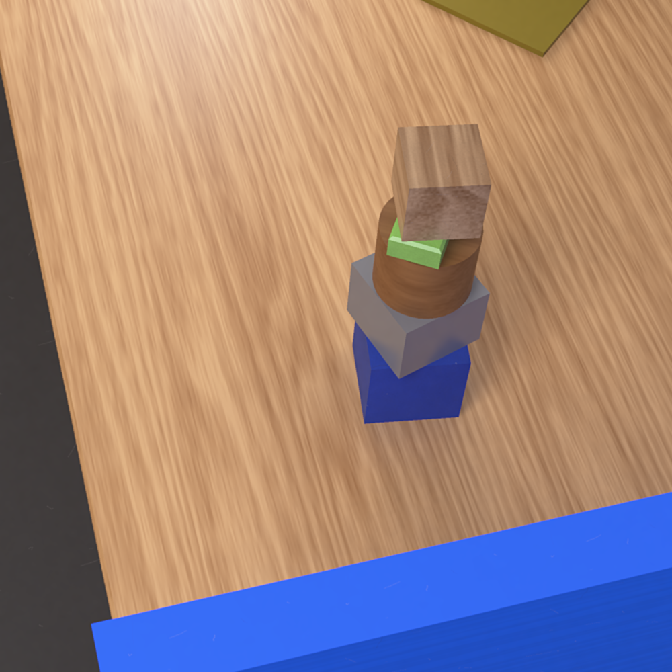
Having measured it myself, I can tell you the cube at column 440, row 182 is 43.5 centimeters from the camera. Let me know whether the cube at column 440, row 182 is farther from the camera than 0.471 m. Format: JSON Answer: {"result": false}
